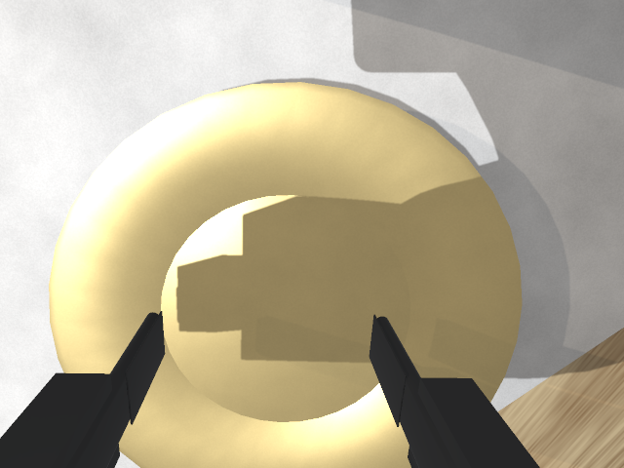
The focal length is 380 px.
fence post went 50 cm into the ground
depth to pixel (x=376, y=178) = 15.9 cm
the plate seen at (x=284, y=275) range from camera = 17.4 cm
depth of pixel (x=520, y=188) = 17.7 cm
